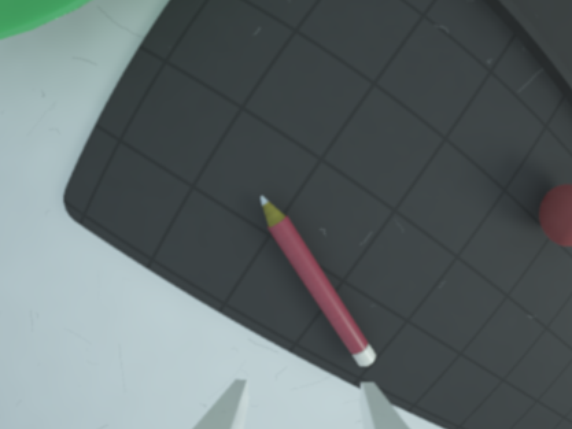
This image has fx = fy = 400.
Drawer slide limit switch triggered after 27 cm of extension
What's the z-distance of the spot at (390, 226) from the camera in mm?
~192 mm

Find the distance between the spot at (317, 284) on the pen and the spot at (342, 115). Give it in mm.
~80 mm

